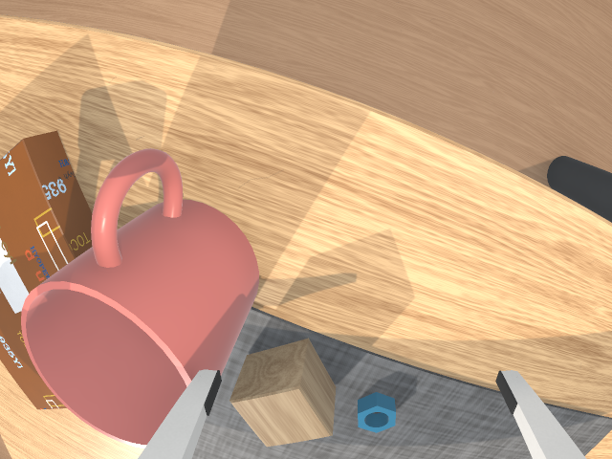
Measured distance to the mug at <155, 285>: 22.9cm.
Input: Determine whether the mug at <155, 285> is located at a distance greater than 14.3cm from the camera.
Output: Yes.
